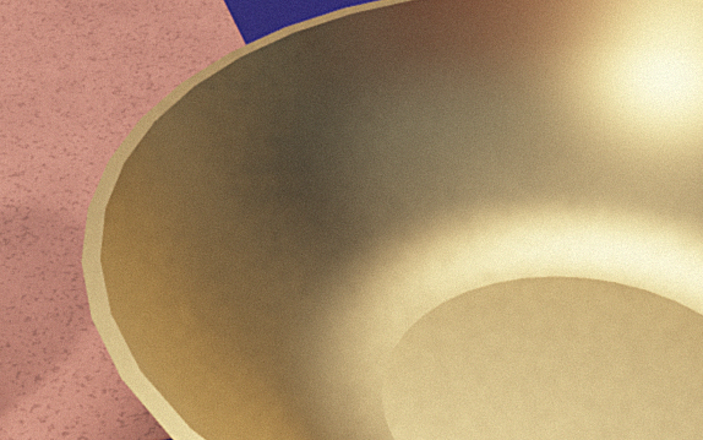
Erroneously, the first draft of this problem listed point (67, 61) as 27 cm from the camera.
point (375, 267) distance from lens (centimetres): 28
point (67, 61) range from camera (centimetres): 37
